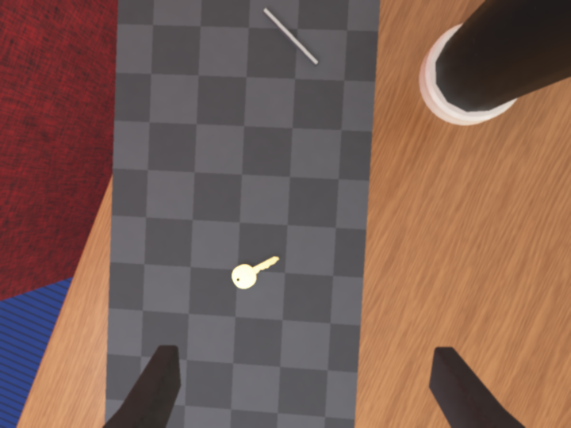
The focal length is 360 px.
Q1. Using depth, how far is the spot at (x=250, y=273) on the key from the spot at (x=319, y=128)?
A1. 15.9 cm

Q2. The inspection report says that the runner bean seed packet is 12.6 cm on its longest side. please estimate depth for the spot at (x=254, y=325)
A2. 36.8 cm

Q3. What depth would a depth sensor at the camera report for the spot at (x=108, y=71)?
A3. 83.4 cm

